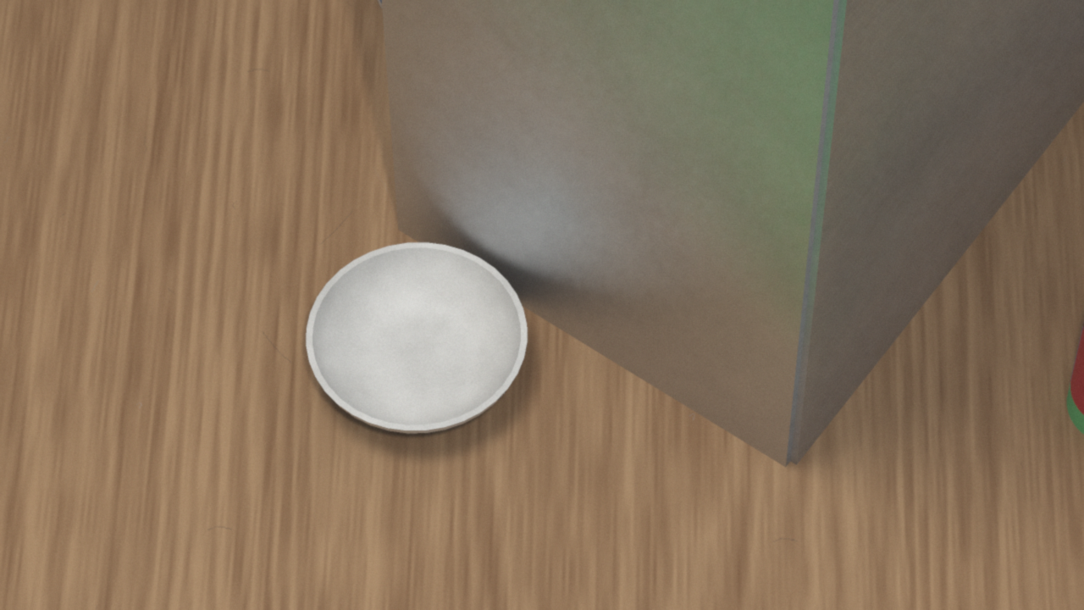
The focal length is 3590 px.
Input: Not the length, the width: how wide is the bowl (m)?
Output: 0.1 meters
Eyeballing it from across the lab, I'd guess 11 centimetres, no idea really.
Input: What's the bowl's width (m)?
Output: 0.1 meters
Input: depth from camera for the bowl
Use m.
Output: 1.71 meters
